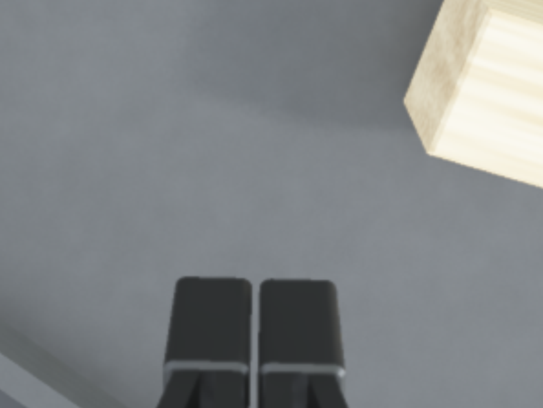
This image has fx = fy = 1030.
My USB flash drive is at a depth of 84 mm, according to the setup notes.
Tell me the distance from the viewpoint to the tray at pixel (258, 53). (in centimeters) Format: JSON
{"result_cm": 20.3}
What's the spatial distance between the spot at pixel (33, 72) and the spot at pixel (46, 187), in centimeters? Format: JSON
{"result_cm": 2.5}
